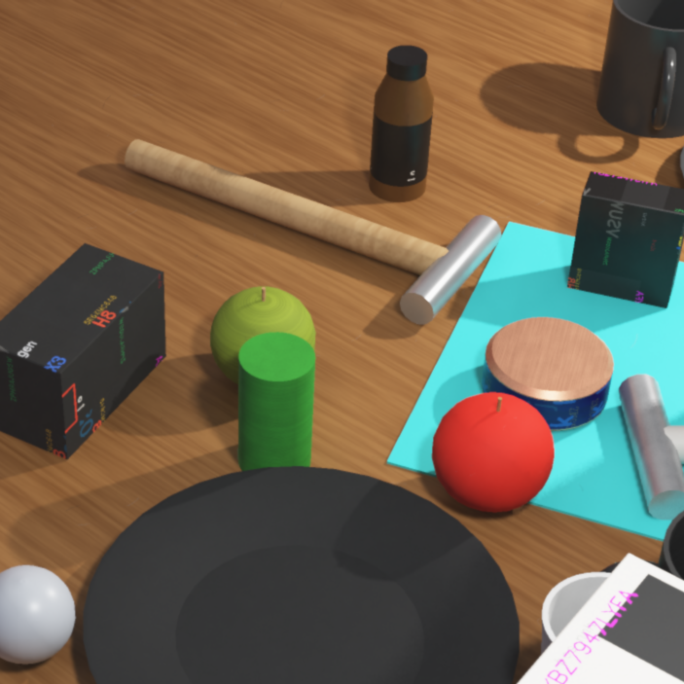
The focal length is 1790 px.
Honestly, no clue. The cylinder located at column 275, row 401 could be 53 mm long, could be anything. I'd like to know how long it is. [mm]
86 mm

